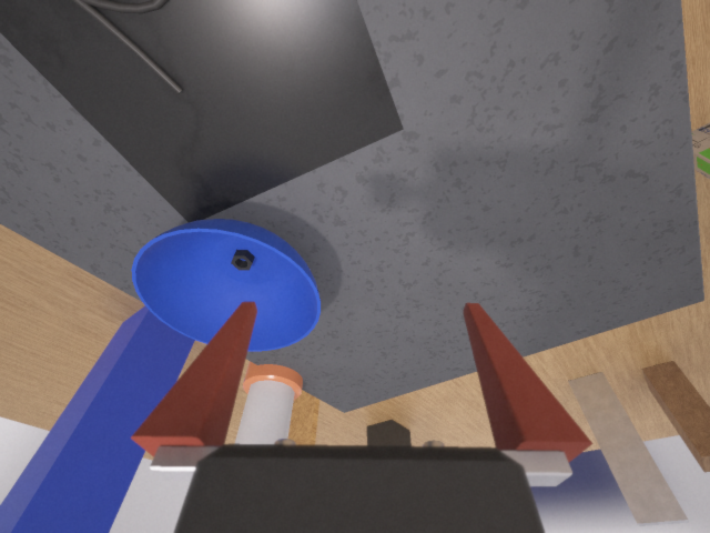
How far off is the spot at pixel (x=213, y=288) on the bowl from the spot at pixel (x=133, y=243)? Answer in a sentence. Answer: The spot at pixel (x=213, y=288) on the bowl and the spot at pixel (x=133, y=243) are 8.8 centimeters apart.
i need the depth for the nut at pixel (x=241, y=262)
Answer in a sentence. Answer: The scene depth at the nut at pixel (x=241, y=262) is 33.4 centimeters.
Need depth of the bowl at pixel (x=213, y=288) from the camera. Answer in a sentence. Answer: In camera coordinates, the bowl at pixel (x=213, y=288) has a depth of 35.5 centimeters.
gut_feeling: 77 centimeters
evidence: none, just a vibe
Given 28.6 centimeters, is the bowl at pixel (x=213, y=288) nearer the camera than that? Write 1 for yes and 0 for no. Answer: 0
